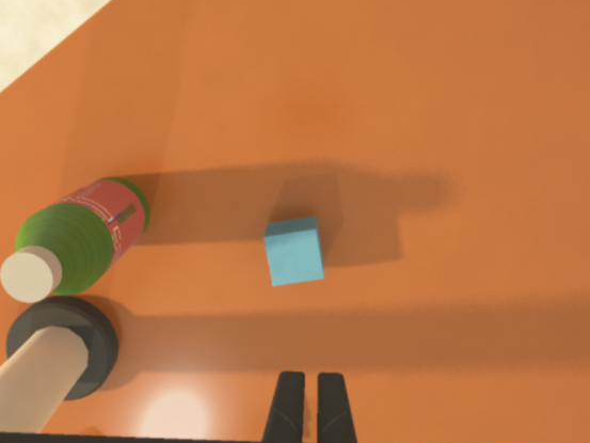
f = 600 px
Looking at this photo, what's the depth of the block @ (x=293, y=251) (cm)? That's 45.1cm.
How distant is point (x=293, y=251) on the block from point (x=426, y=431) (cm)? It comes to 21.7cm.
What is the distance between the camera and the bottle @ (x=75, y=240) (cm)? About 36.7cm.
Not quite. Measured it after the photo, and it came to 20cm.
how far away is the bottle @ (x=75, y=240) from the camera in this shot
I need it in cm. 20cm from the camera.
